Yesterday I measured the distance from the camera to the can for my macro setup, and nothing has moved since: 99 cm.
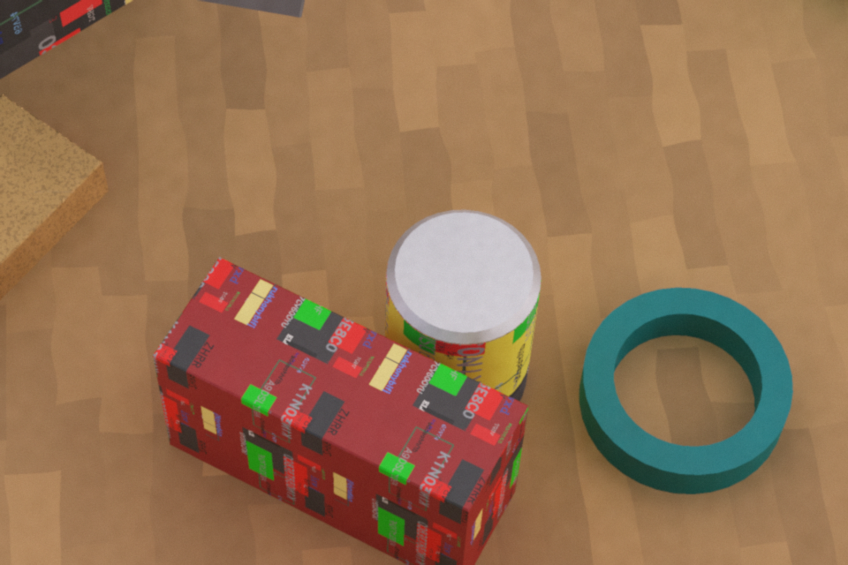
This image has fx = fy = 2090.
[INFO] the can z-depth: 99 cm
